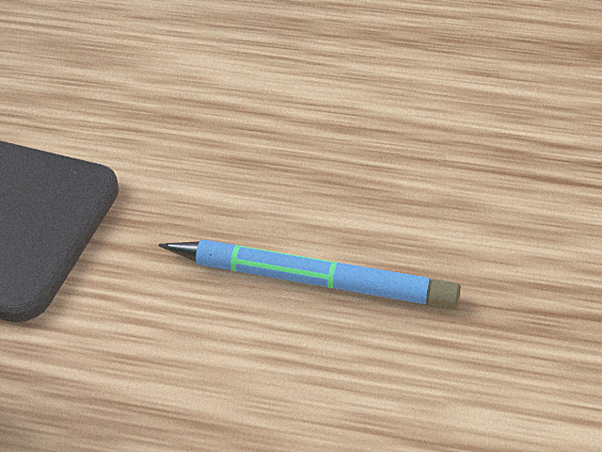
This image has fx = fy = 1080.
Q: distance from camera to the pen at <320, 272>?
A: 14.7 inches
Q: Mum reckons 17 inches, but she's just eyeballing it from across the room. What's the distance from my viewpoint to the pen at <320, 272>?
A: 14.7 inches
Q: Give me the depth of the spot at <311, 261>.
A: 14.8 inches
